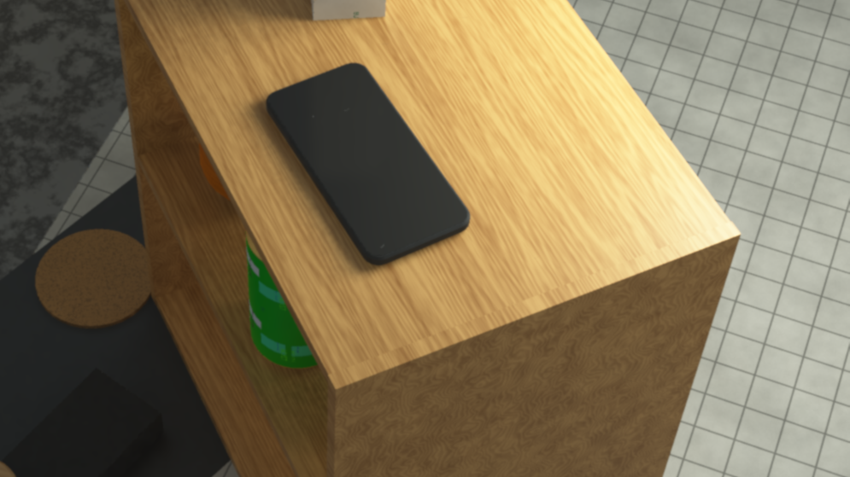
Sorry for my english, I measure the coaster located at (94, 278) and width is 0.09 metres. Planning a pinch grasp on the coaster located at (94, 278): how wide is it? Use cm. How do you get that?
Actual size ≈ 9.0 cm (your figure)
Answer: 9.0 cm
